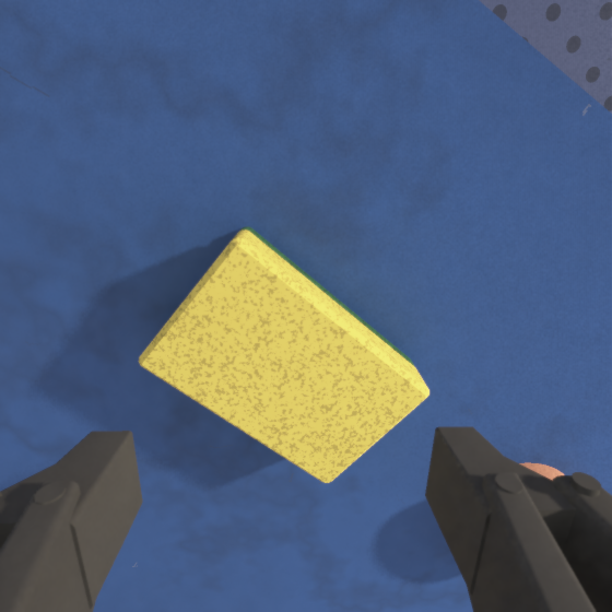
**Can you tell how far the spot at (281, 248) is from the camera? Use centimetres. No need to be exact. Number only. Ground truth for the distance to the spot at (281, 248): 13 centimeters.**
13

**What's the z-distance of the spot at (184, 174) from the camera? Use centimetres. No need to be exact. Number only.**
12

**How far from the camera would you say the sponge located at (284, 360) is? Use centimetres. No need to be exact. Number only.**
12

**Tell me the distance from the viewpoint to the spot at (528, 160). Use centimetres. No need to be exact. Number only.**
12

